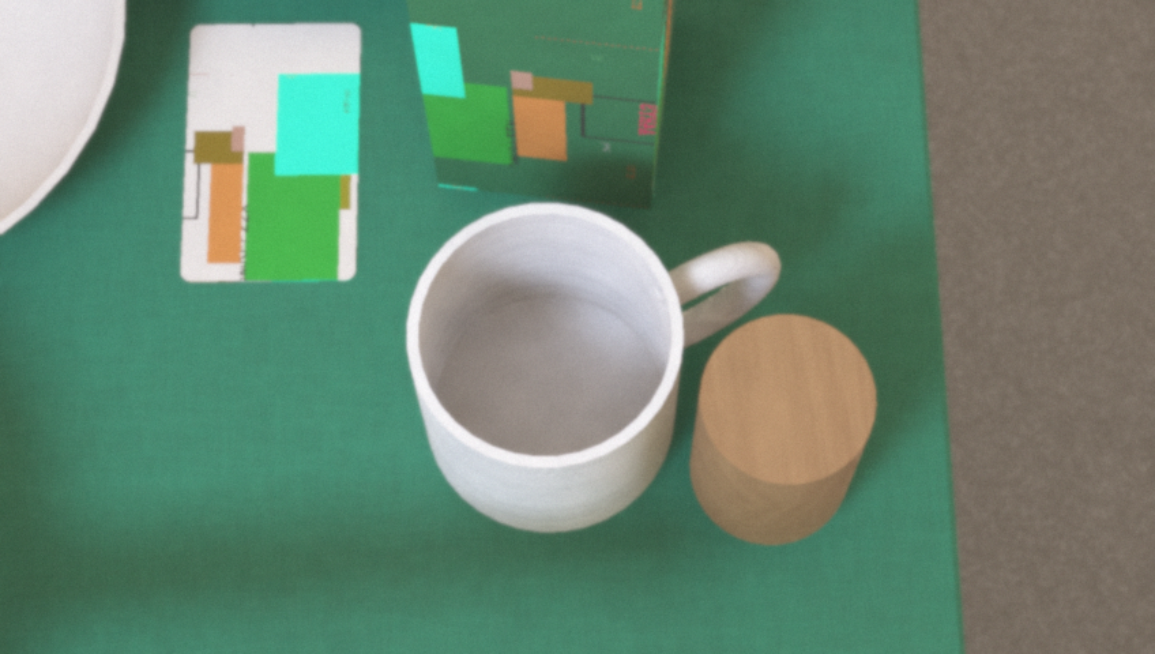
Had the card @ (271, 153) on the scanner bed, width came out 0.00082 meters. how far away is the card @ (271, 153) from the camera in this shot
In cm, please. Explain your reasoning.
0.00082 meters can't be right, so I'll go by the picture.
Real span ≈ 5.4 cm
Endpoints: (186, 150), (356, 154)
Span in the image = sqrt((356 - 186)^2 + (154 - 150)^2) = 170 px
Focal length ≈ 2520 px
Depth = focal length * real span / span in the image = 2520 * 5.4 / 170 = 80.0 cm
